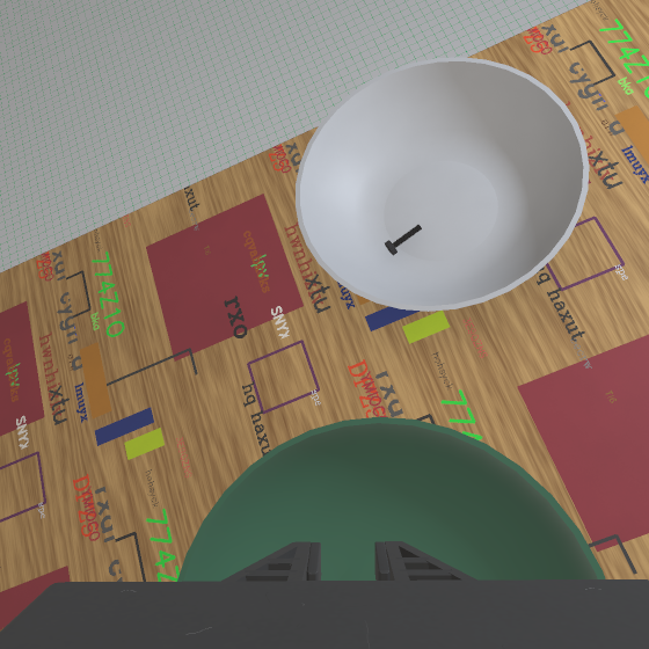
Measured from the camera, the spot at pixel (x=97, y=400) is 42.5 centimetres away.
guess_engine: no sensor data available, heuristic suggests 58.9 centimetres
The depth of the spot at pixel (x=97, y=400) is 42.5 centimetres.
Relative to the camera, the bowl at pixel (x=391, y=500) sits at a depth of 34.3 centimetres.
